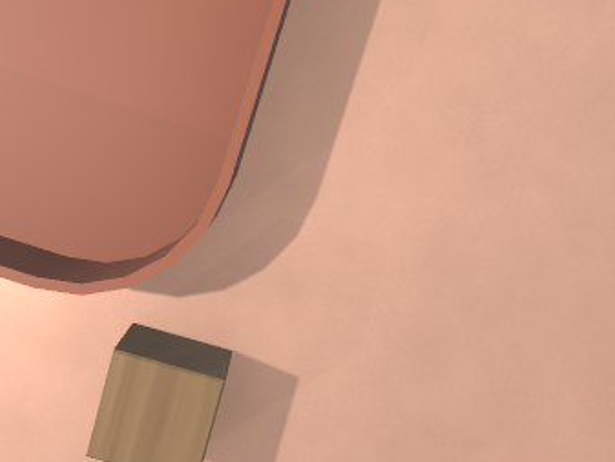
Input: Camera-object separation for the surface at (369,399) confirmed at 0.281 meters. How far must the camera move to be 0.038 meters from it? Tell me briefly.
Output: That would be 0.243 meters.
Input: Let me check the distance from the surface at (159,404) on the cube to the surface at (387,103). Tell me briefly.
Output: Straight line: 0.111 meters.
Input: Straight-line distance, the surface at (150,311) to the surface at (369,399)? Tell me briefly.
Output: It comes to 0.074 meters.
